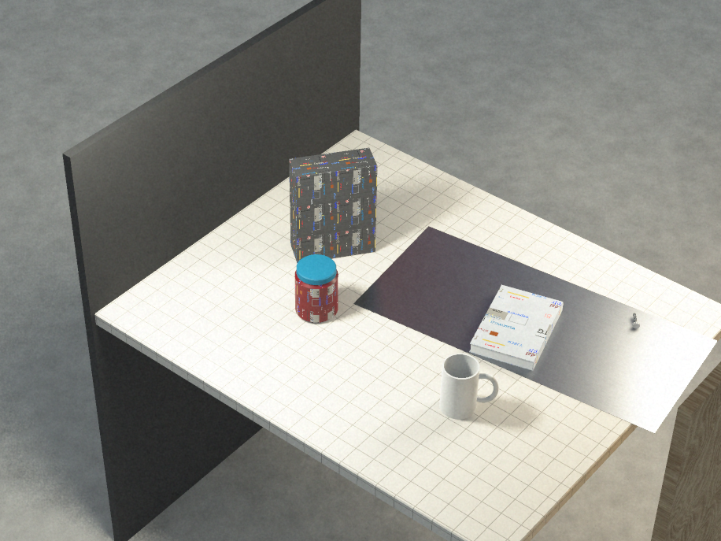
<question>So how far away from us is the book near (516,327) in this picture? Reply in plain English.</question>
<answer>Depth: 2.97m.</answer>
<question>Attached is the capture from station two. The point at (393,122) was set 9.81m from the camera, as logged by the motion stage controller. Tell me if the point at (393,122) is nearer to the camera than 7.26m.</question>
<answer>no</answer>
